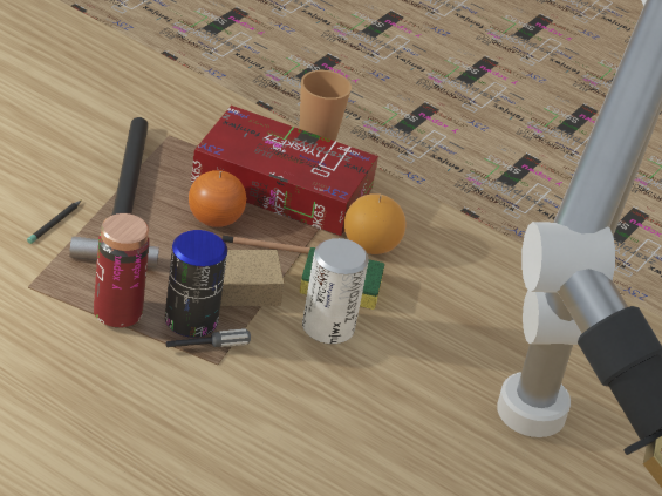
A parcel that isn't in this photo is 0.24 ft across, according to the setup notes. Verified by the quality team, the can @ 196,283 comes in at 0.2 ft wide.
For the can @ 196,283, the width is 0.2 ft.
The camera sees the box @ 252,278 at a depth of 7 ft.
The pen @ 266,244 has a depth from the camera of 7.4 ft.
